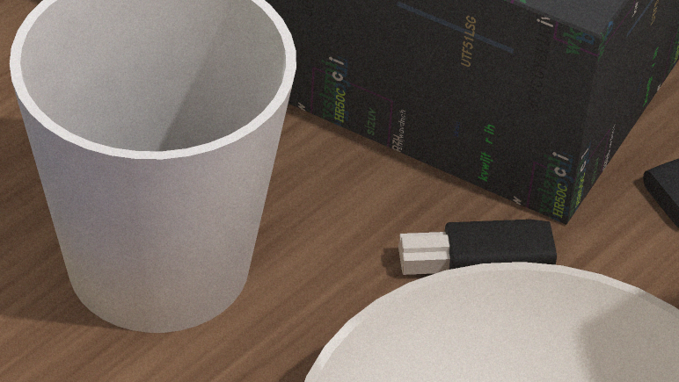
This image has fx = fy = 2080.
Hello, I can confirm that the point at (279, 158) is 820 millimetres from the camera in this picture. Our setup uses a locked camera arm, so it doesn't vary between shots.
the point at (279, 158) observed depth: 820 millimetres
